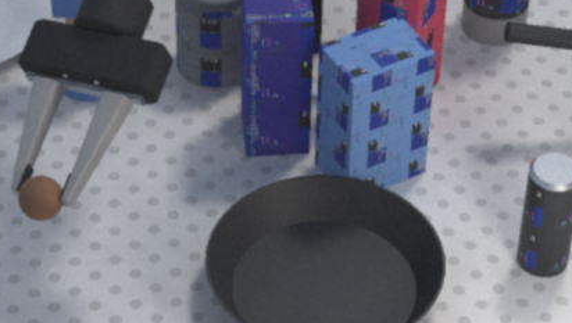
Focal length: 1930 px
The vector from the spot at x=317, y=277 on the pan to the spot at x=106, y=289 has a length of 0.2 m.
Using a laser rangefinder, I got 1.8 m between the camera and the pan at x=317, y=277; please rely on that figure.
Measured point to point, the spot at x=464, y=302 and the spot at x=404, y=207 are 0.1 m apart.
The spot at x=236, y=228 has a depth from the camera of 1.8 m.
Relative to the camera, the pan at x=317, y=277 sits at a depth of 1.8 m.
